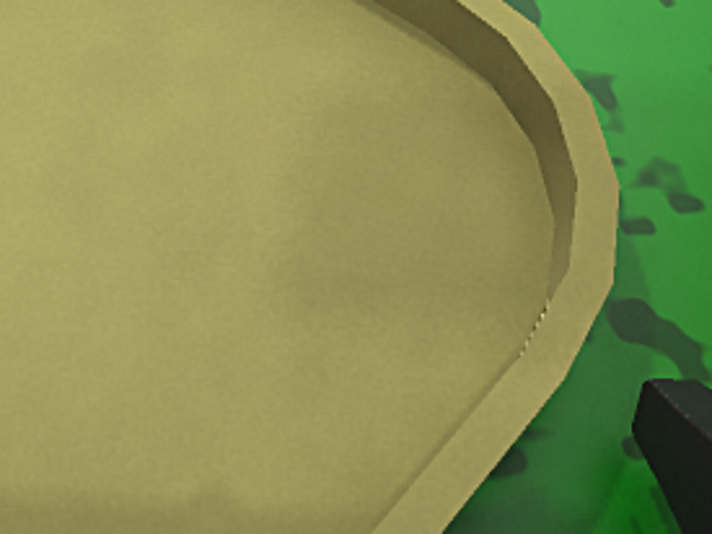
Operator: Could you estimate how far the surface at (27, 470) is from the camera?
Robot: 0.102 meters
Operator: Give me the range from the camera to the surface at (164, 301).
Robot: 0.114 meters
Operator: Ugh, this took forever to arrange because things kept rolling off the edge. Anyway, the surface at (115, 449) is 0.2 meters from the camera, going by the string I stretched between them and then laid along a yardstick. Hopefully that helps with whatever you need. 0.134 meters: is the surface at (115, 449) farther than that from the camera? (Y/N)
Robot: Y
